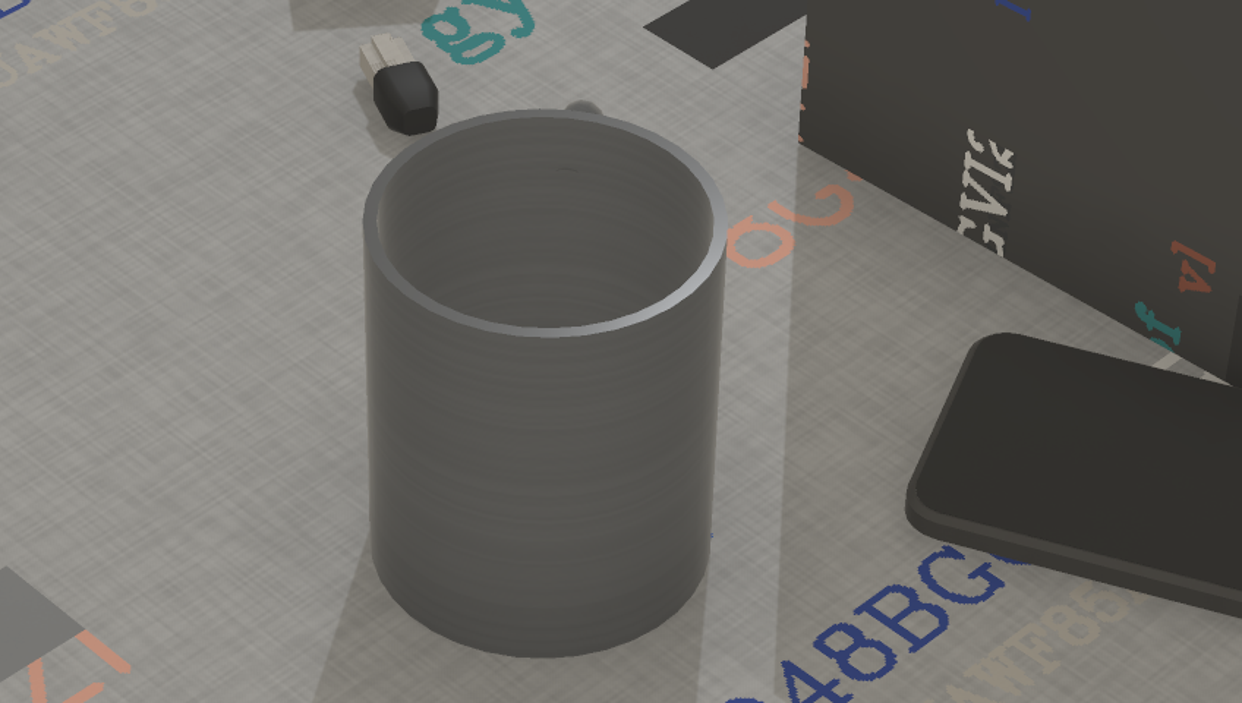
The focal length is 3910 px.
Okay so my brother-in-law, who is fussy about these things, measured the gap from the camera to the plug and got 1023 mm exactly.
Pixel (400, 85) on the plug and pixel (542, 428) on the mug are 208 mm apart.
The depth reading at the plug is 1023 mm.
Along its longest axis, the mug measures 124 mm.
